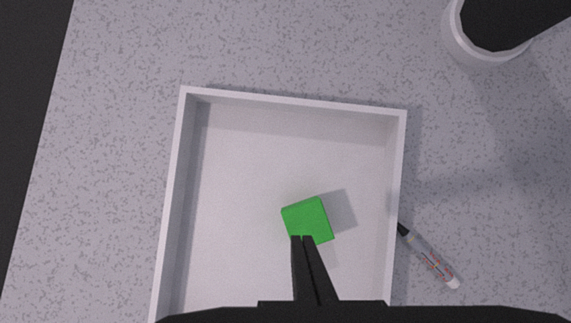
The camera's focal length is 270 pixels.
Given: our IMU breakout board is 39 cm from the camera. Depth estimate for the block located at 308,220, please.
~24.5 cm
